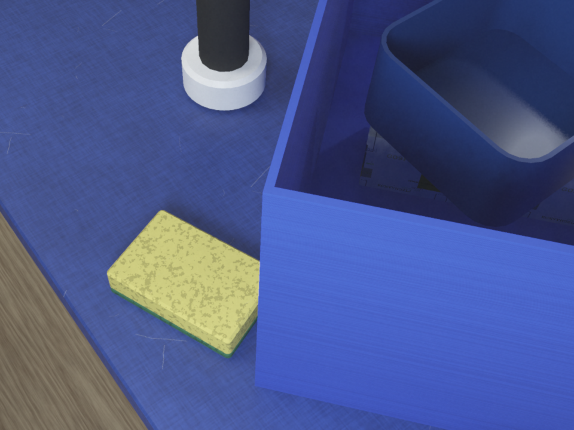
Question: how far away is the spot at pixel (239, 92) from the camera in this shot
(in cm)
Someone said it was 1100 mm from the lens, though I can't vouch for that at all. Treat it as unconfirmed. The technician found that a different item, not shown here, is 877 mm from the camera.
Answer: Approximately 68.8 cm.

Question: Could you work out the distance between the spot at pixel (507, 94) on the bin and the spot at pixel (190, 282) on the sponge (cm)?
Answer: 27.8 cm or so.

